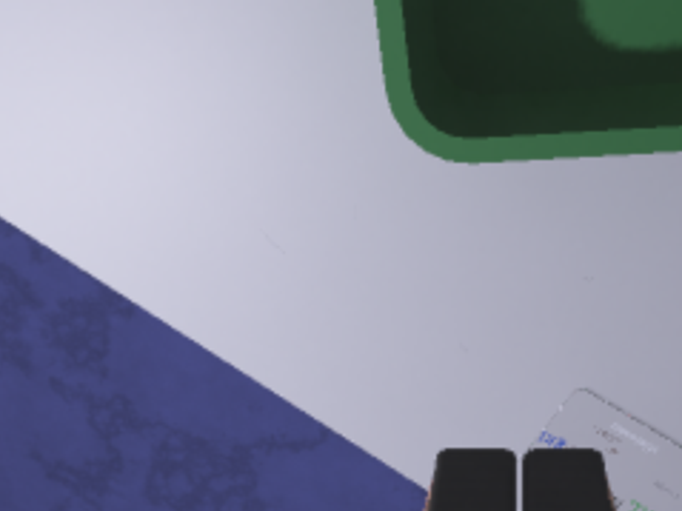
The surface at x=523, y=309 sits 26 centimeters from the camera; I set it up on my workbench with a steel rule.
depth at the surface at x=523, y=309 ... 26 centimeters
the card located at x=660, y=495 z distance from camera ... 27 centimeters
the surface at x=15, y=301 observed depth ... 135 centimeters
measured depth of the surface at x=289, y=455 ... 135 centimeters
